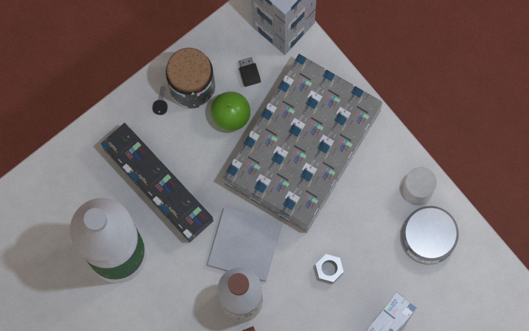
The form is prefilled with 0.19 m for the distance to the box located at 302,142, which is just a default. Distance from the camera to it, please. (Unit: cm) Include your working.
Physical span ≈ 23.0 cm
Edge pixels: (263, 206), (341, 78)
Span in the image = sqrt((341 - 263)^2 + (206 - 78)^2) = 150 px
Focal length ≈ 1610 px
Distance = focal length * physical span / span in the image = 1610 * 23.0 / 150 = 246.9 cm
